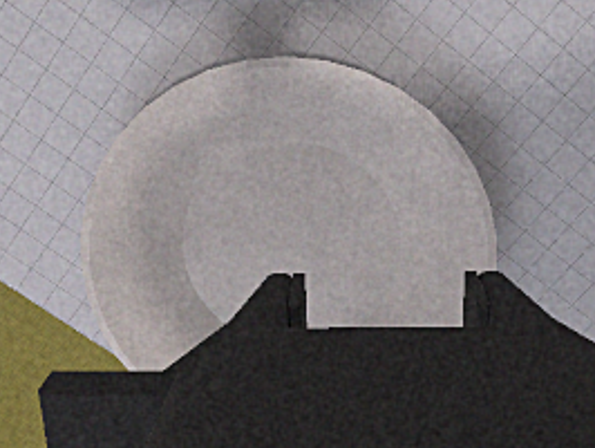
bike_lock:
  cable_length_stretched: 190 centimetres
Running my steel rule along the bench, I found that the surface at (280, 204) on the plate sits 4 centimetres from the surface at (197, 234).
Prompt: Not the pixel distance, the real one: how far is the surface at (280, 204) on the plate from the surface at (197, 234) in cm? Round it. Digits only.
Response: 4

